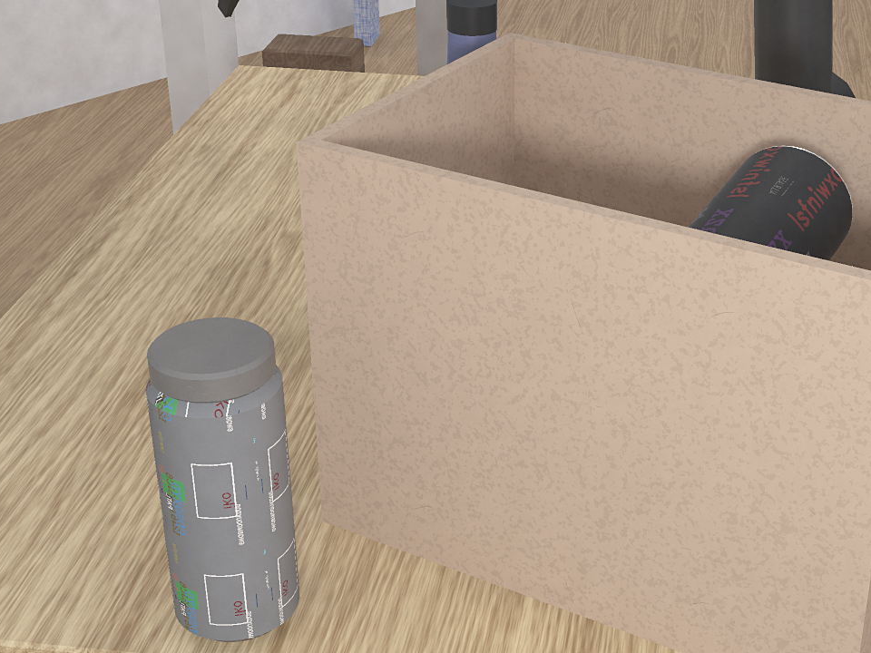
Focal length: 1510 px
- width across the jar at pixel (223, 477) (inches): 2
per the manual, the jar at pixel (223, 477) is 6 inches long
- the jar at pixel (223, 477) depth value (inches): 26
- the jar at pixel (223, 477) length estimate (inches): 6
